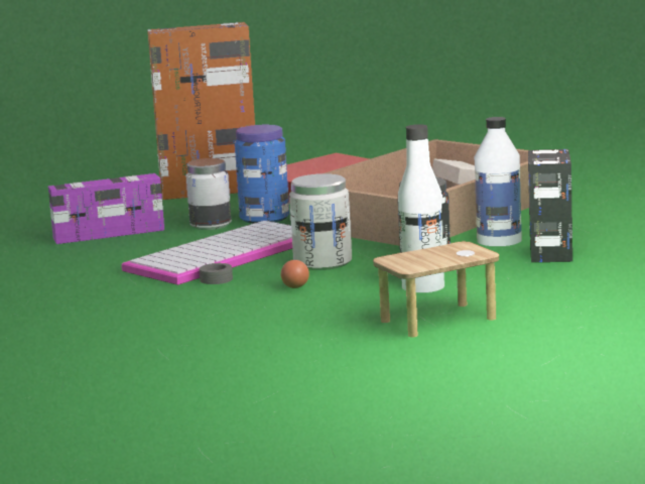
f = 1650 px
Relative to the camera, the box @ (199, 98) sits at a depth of 2.91 metres.
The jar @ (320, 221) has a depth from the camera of 2.42 metres.
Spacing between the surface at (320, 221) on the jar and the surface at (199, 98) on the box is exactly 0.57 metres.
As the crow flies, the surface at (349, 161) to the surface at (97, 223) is 0.51 metres.
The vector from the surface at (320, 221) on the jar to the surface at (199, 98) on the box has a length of 0.57 metres.
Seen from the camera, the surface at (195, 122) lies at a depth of 2.89 metres.
